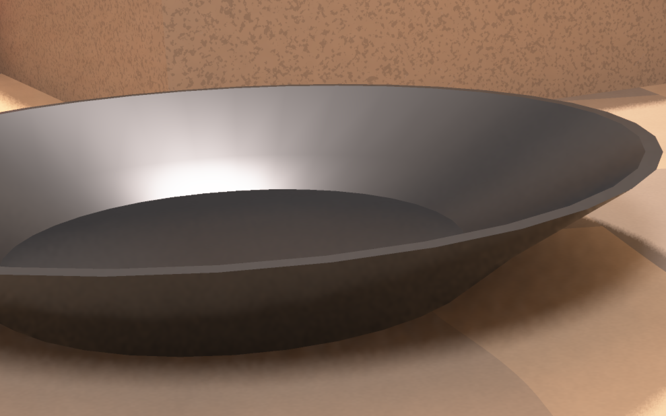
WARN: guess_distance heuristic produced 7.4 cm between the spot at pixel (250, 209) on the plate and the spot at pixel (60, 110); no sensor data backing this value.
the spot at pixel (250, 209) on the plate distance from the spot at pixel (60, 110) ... 6.1 cm.
